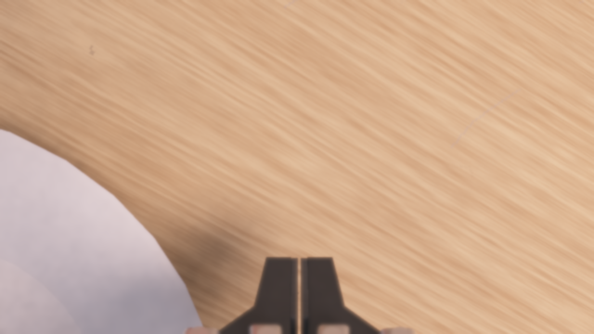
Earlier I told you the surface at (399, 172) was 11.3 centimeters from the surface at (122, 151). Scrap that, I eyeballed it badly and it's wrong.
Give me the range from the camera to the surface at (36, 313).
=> 15.7 centimeters
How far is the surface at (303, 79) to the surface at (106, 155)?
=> 7.6 centimeters
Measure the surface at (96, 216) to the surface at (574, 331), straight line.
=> 18.4 centimeters
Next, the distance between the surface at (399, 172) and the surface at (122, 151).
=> 10.1 centimeters
